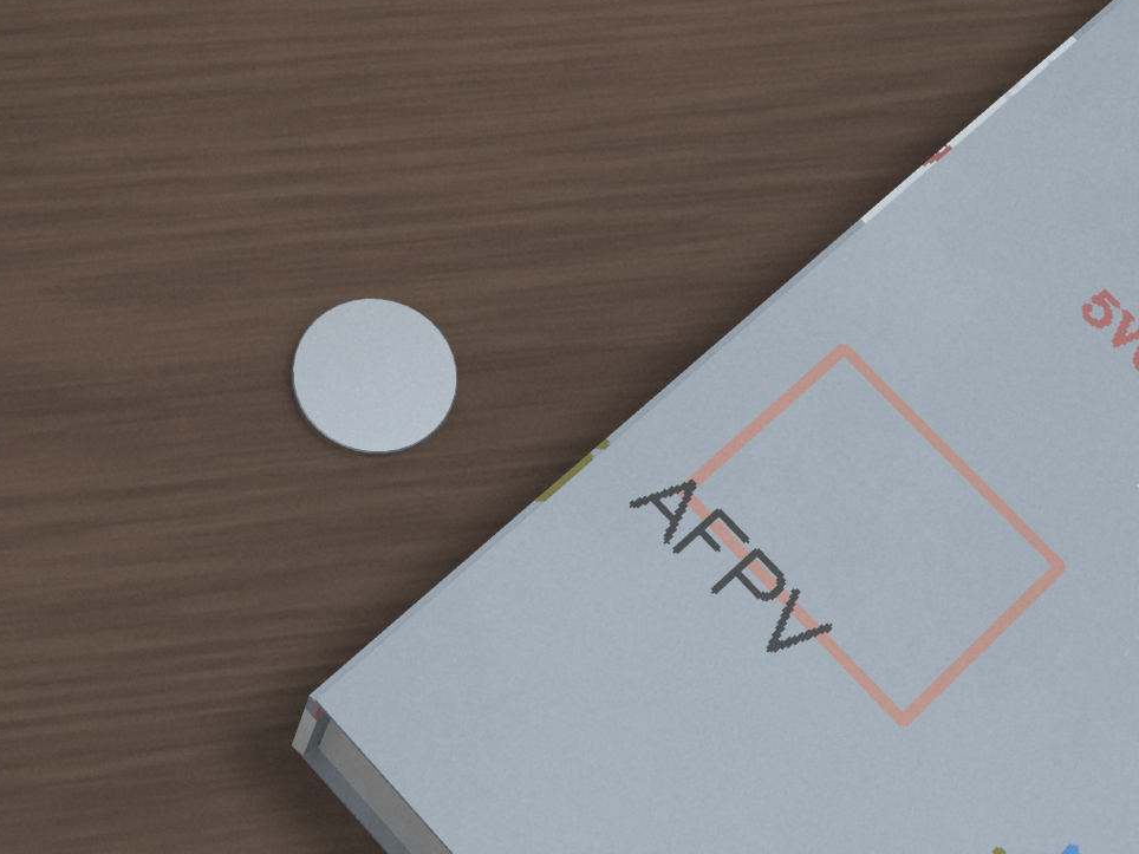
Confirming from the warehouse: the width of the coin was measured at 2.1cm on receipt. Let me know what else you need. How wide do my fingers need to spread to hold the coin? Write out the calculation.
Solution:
True size = 2.1 cm (given)
So the width is 2.1 cm.
